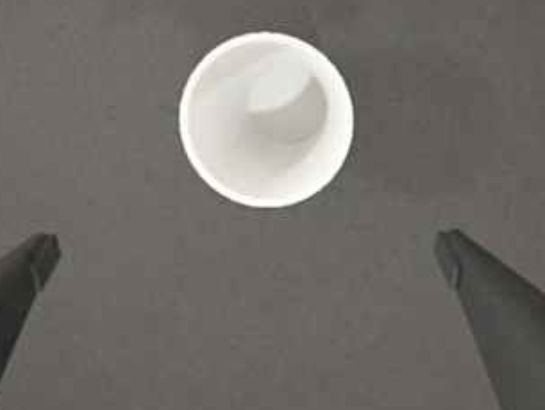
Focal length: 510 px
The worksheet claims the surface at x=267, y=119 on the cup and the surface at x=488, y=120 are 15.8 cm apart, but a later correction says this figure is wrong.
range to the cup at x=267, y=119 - 31.5 cm
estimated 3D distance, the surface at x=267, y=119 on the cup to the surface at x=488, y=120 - 13.9 cm
